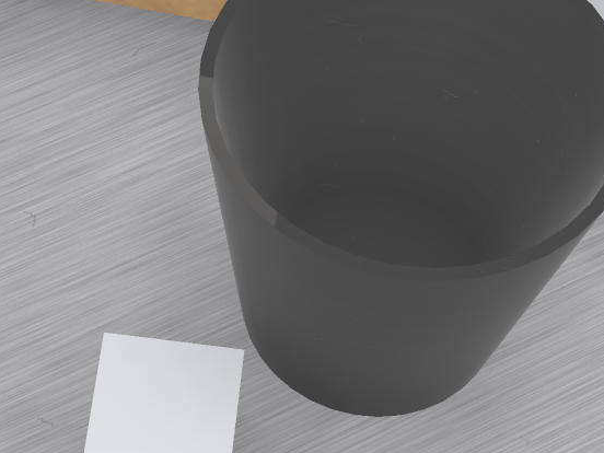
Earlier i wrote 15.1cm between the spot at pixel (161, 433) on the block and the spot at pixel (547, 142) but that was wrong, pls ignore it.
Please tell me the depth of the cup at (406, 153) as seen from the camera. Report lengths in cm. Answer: 47.1cm
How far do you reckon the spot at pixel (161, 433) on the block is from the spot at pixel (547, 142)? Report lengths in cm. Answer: 11cm
